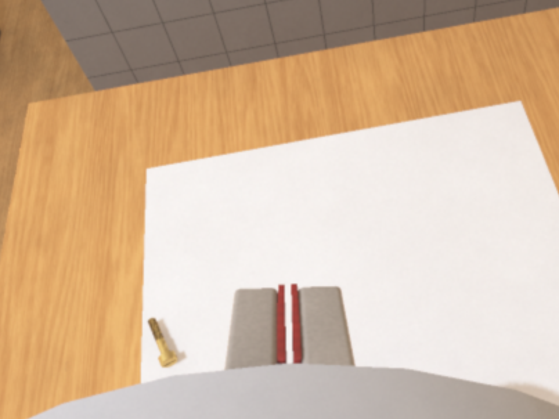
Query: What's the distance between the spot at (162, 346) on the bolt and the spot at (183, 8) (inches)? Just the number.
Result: 15.8
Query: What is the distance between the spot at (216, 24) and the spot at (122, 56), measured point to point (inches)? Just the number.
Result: 4.5
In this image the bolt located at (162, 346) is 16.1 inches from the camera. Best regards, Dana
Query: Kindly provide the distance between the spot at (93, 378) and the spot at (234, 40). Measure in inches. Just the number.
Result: 16.9
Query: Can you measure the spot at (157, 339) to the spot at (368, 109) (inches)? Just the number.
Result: 9.2
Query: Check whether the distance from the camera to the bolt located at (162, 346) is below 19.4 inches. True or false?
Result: True.
